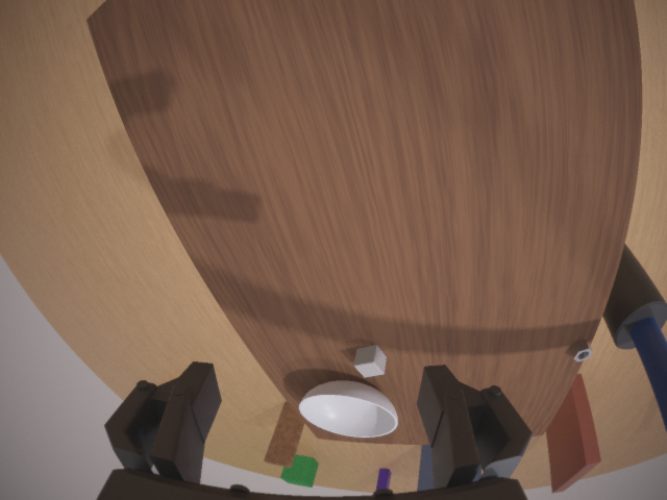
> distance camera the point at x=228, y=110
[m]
0.253 m
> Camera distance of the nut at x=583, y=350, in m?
0.308 m
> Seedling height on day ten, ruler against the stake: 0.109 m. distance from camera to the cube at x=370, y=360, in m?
0.372 m
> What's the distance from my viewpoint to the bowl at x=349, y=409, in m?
0.498 m
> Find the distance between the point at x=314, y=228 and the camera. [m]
0.308 m
